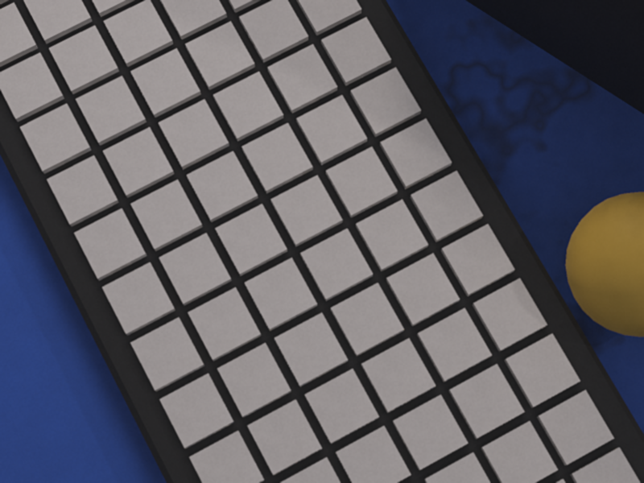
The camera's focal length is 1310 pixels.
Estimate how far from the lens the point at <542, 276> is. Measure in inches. Approximately 15.5 inches.
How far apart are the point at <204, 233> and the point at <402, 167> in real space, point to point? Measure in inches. Approximately 2.5 inches.
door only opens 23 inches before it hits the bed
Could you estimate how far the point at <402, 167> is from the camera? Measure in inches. Approximately 15.7 inches.
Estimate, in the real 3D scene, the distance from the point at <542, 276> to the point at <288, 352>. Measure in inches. Approximately 3.1 inches.
